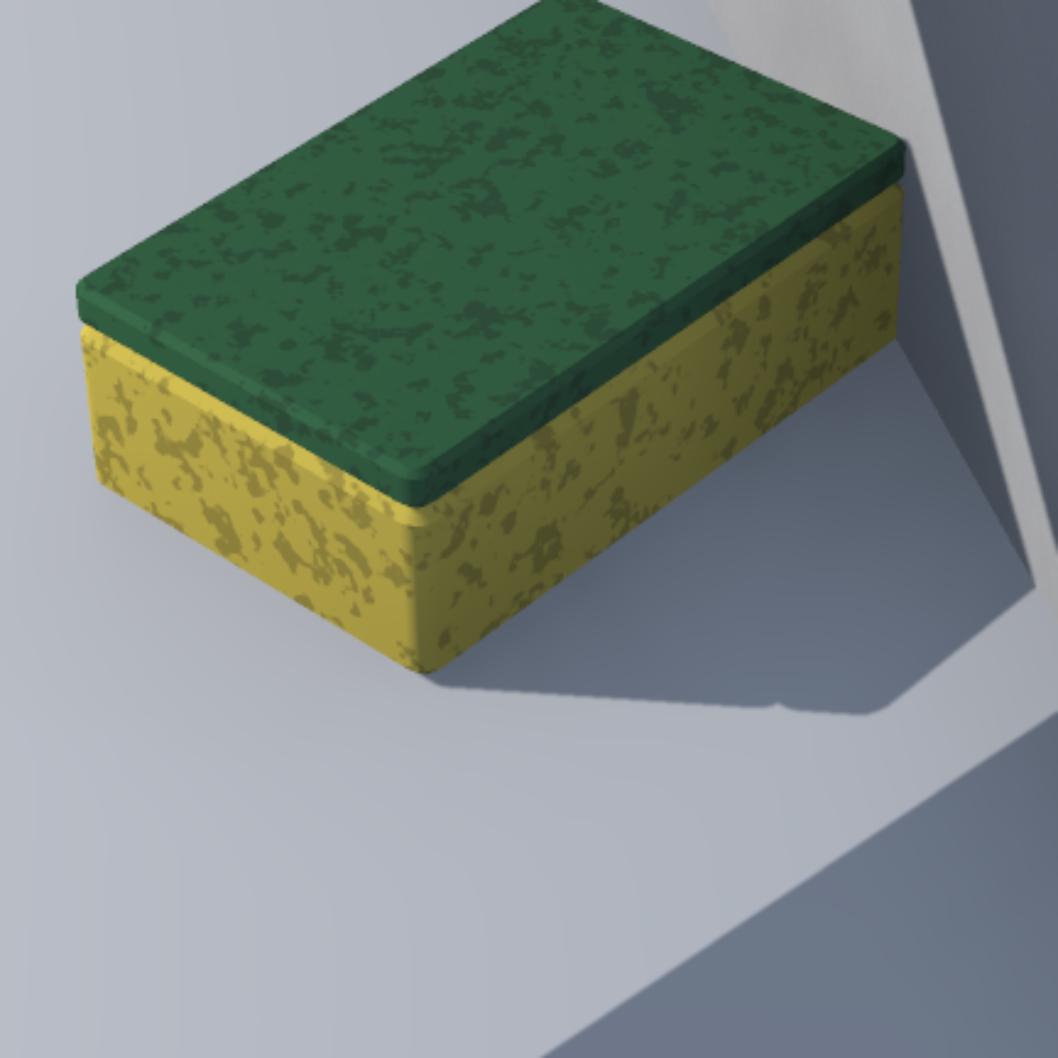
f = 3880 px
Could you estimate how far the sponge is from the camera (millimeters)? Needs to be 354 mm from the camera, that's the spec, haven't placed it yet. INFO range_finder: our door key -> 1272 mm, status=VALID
469 mm
